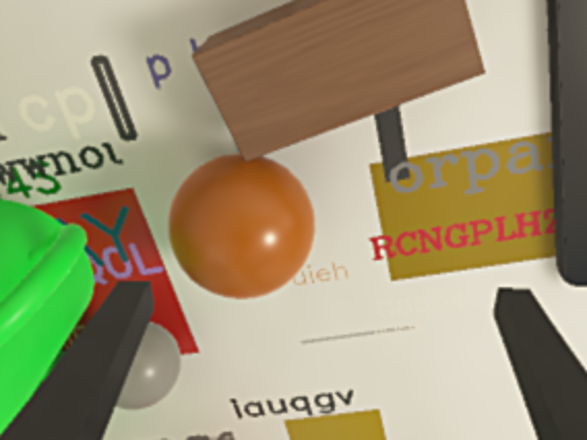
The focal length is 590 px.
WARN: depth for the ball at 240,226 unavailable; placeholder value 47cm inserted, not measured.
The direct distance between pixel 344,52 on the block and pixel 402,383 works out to 18cm.
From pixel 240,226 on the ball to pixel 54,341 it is 10cm.
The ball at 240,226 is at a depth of 20cm.
